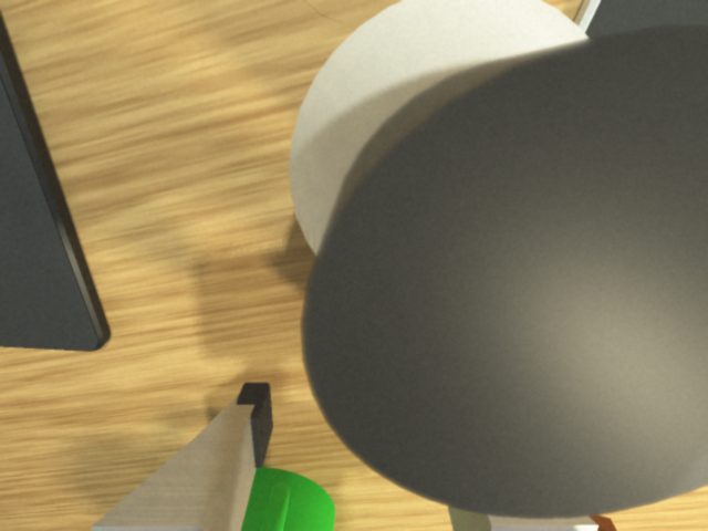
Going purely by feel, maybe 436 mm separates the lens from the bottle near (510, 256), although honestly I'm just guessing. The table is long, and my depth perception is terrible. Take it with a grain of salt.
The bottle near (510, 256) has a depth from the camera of 17 mm.
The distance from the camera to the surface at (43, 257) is 156 mm.
